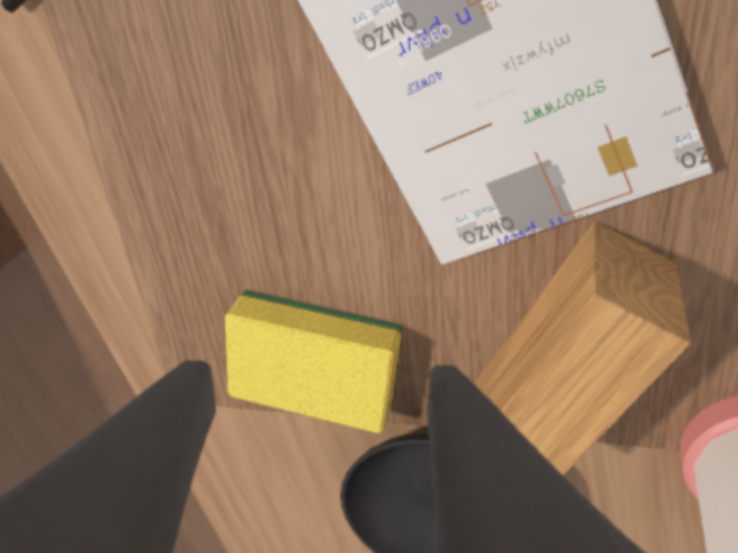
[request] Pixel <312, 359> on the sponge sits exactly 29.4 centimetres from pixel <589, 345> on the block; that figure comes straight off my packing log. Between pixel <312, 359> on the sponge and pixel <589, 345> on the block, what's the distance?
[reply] 29.4 centimetres
